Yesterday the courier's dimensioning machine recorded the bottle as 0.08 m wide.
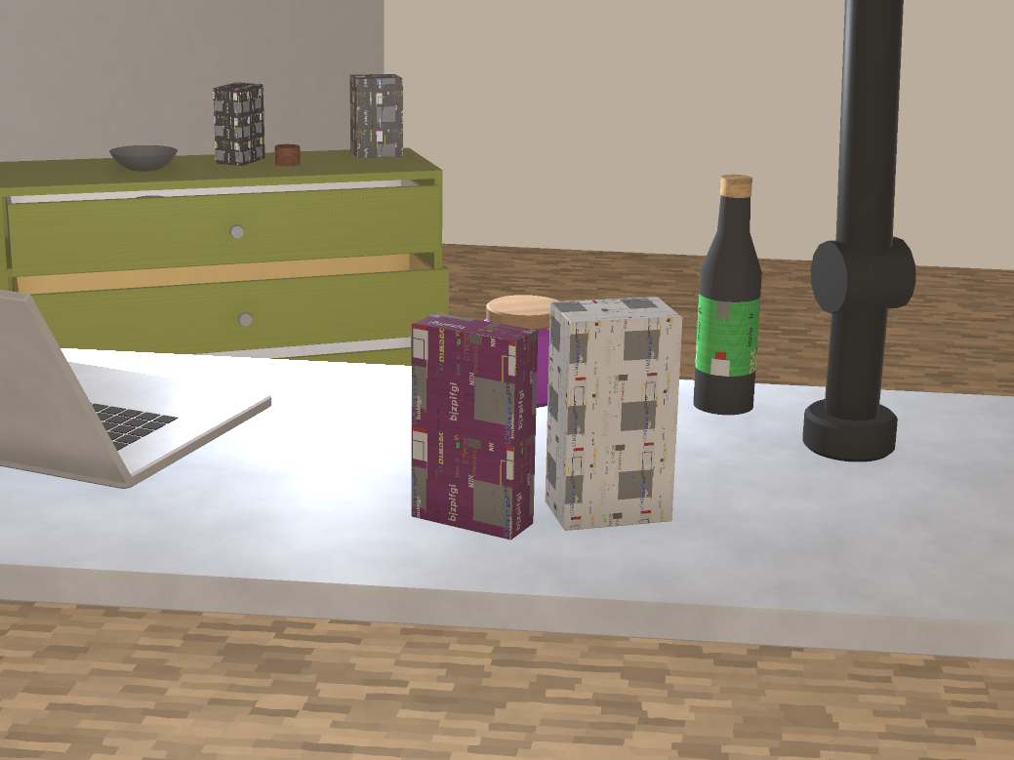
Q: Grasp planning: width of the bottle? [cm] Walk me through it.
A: Actual span ≈ 8.0 cm, as given
No estimate is needed, so the answer is 8.0 cm.
